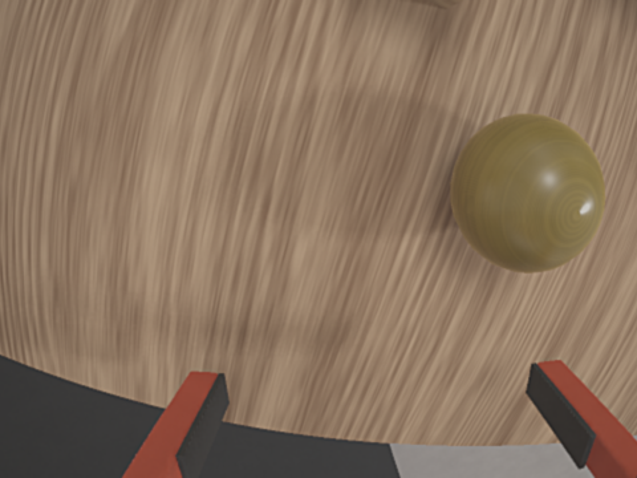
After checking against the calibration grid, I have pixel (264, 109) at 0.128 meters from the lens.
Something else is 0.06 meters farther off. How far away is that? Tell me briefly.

It works out to 0.188 meters.

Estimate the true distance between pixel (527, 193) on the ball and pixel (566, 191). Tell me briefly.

The vector from pixel (527, 193) on the ball to pixel (566, 191) has a length of 0.011 meters.

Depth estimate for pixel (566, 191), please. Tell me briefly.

Relative to the camera, pixel (566, 191) sits at a depth of 0.092 meters.

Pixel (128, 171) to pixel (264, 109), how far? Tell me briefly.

A straight line from pixel (128, 171) to pixel (264, 109) would be 0.052 meters long.

